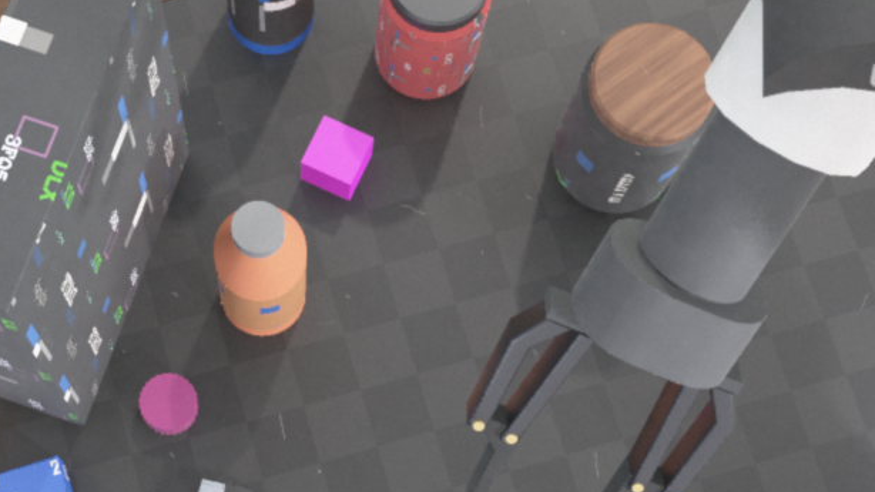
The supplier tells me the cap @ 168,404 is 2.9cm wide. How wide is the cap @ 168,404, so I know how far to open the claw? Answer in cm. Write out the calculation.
Real span = 2.9 cm, as given
No estimate is needed, so the answer is 2.9 cm.
